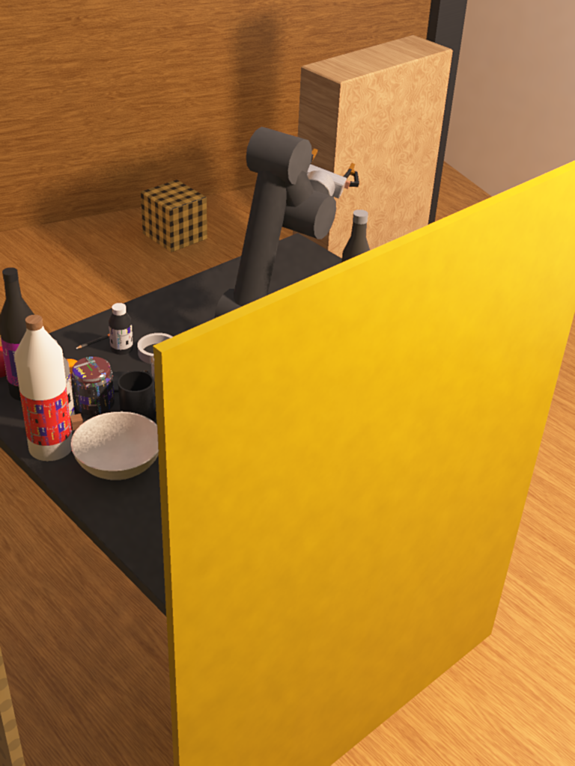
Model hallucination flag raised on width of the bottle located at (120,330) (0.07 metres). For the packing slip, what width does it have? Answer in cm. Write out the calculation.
Depth ~ 225.2 cm
Edges: (109, 329), (131, 328)
Size in pixels = sqrt((131 - 109)**2 + (329 - 328)**2) = 22 px
Focal length ~ 1000 px
True size = depth * size in pixels / focal length = 225.2 * 22 / 1000 = 5.0 cm
